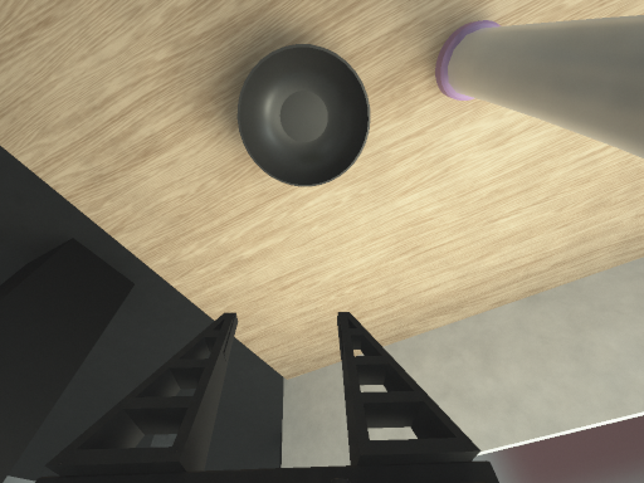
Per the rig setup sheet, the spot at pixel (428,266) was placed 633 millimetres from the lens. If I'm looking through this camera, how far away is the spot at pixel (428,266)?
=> 633 millimetres
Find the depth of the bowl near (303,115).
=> 414 millimetres
